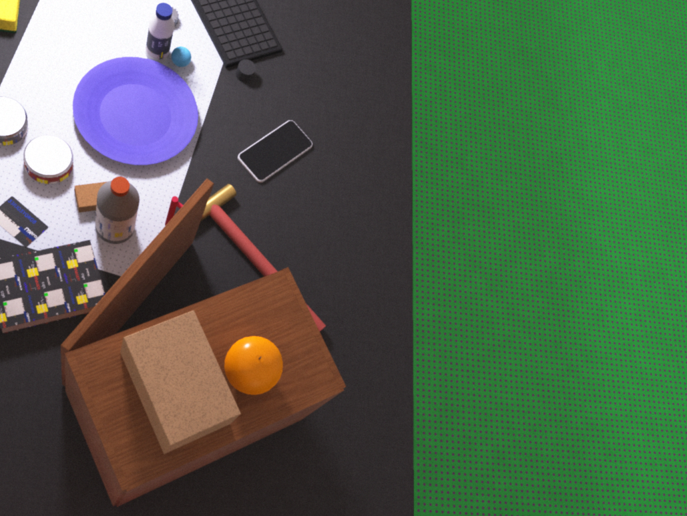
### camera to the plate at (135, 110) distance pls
1.6 m

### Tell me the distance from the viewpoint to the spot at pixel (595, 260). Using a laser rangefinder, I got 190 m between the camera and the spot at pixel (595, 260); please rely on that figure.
I think there's been a mix-up: it looks like 2.64 m, not 190 m.

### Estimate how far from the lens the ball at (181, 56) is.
1.63 m

